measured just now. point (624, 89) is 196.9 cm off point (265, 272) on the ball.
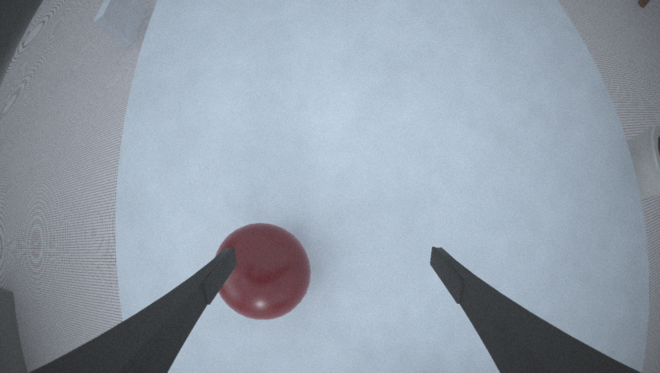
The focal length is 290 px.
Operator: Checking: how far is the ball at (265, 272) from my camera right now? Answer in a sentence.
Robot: The camera sees the ball at (265, 272) at a depth of 17 cm.
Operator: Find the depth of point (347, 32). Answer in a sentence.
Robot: Along the camera's viewing axis, point (347, 32) is 28.4 cm out.
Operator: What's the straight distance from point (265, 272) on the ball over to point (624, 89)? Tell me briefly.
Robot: Straight-line distance, point (265, 272) on the ball to point (624, 89): 196.9 cm.
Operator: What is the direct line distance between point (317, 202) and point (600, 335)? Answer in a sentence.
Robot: The direct distance between point (317, 202) and point (600, 335) works out to 34.8 cm.
